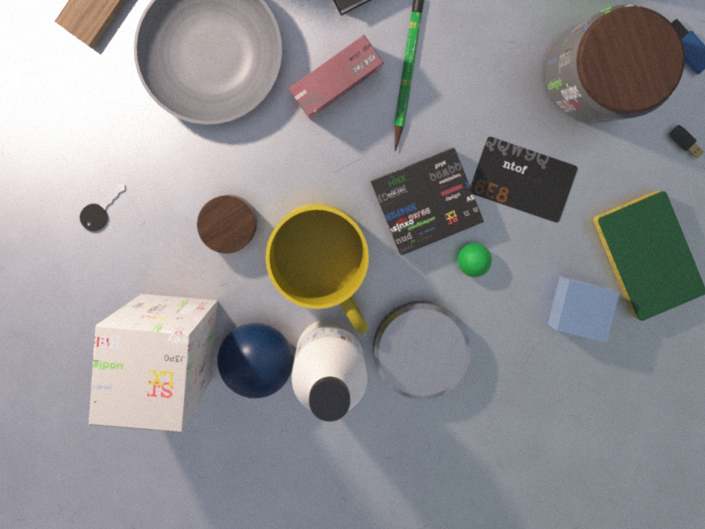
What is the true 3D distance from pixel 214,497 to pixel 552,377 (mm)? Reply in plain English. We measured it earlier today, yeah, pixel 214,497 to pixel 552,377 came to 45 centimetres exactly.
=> I'll go with the given 450 mm.
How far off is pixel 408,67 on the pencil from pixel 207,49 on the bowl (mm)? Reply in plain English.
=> Straight line: 246 mm.
